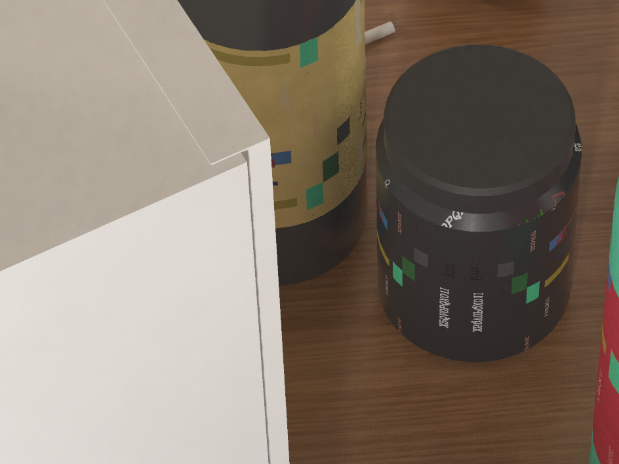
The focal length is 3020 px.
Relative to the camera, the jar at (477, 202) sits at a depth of 109.8 cm.
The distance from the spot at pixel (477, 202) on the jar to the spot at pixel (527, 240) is 3.2 cm.
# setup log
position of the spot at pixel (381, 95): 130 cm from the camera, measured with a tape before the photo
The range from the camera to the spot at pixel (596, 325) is 122.8 cm.
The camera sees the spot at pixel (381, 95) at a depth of 130 cm.
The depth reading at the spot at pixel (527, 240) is 115.1 cm.
